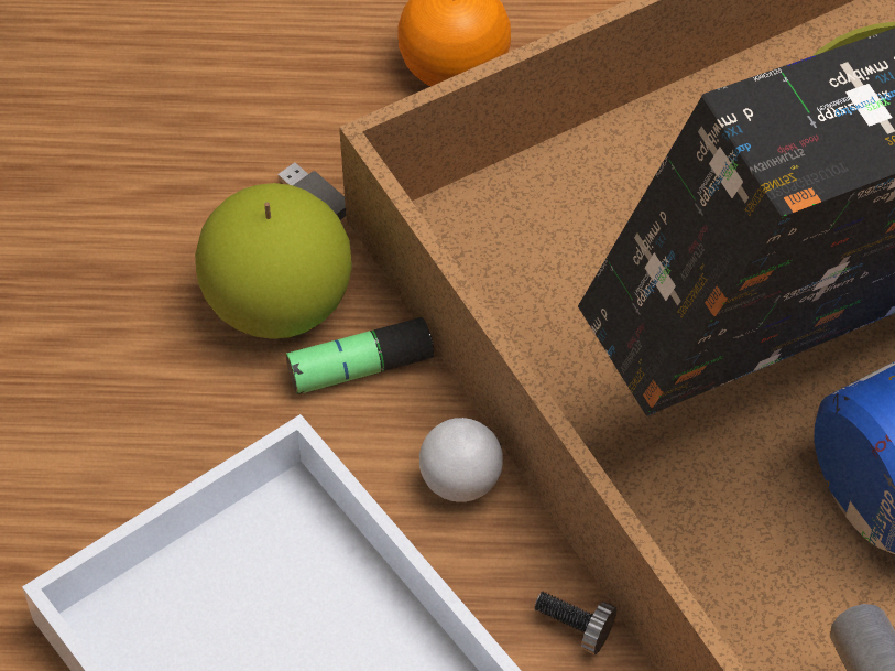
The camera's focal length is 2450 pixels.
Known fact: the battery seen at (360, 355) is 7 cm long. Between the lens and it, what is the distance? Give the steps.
Physical size = 7.0 cm (from the question)
Edges: (289, 374), (430, 336)
Size in pixels = sqrt((430 - 289)^2 + (374 - 336)^2) = 146 px
Depth = focal length * physical size / size in pixels = 2450 * 7.0 / 146 = 117.5 cm
